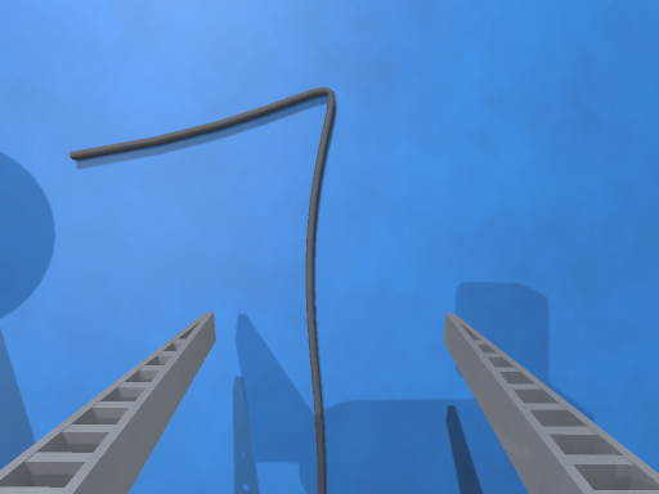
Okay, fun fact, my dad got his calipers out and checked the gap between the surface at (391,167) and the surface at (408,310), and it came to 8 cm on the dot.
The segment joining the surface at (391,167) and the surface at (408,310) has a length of 8 cm.
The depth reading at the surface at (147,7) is 19 cm.
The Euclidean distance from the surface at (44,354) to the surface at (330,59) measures 21 cm.
